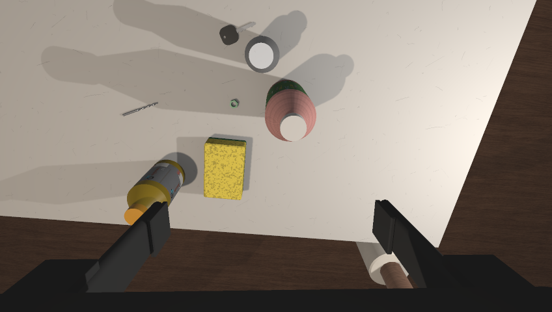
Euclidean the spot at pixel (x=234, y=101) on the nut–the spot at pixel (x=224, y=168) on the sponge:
12cm
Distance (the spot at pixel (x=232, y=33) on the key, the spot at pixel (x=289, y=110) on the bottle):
19cm
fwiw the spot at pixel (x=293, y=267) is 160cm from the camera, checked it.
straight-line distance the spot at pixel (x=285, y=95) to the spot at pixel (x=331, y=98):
15cm
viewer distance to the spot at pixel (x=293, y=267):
160cm
